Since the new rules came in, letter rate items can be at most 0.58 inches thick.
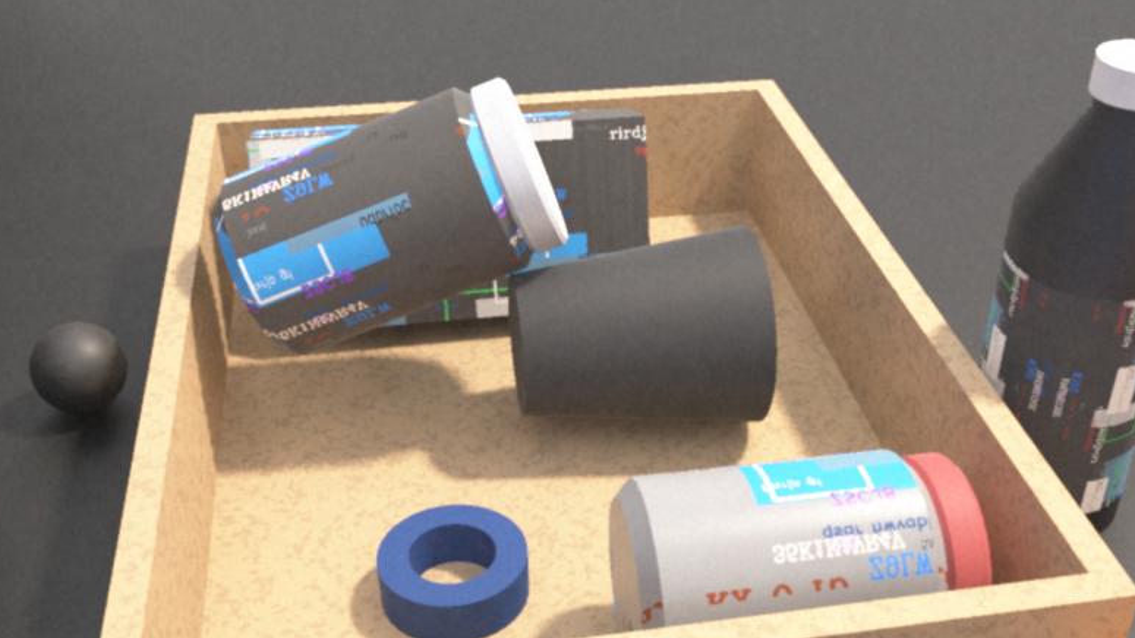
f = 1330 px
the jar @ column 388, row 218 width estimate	3 inches
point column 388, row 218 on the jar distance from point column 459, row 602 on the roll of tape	5.9 inches
